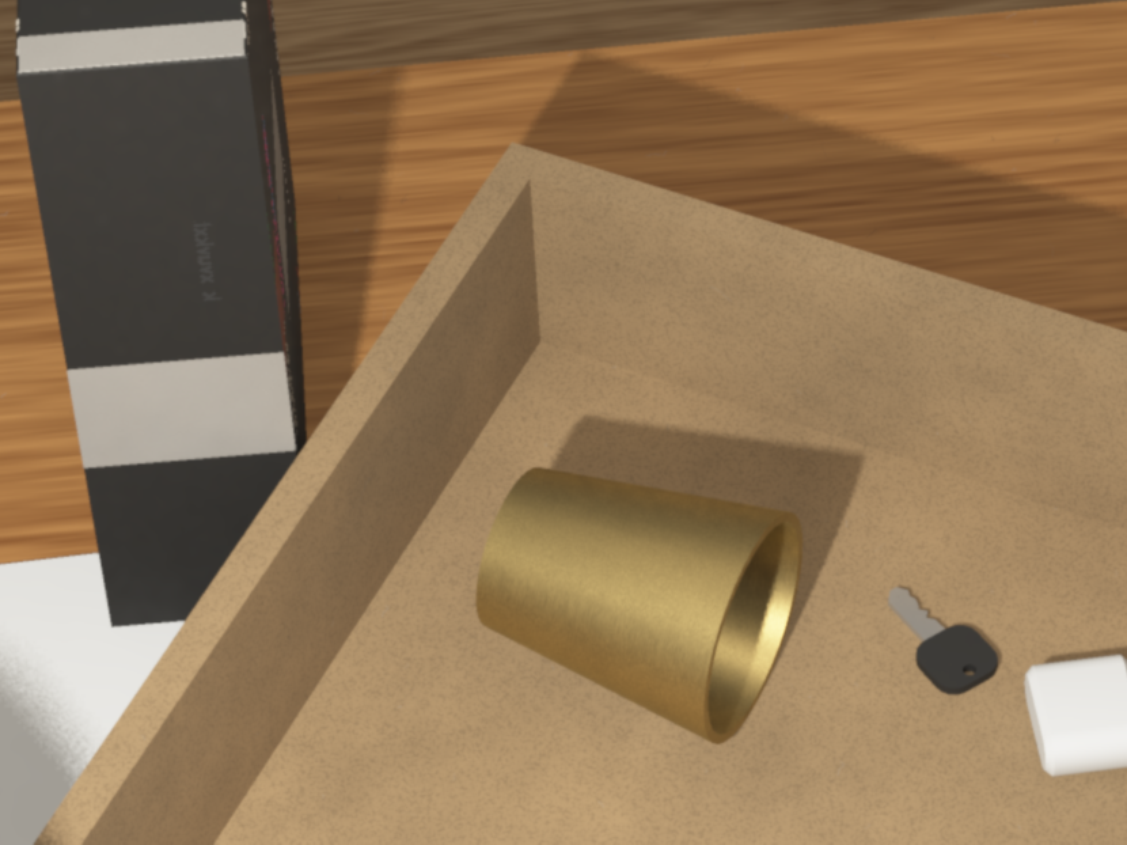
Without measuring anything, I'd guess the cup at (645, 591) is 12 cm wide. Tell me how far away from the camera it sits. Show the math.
Real size ≈ 5.9 cm
Opposite edges: (603, 686), (668, 490)
Apparent size = √((668 − 603)² + (686 − 490)²) = 206 px
Focal length ≈ 4650 px
Distance from the camera = focal length × real size ÷ apparent size = 4650 × 5.9 ÷ 206 = 133.2 cm
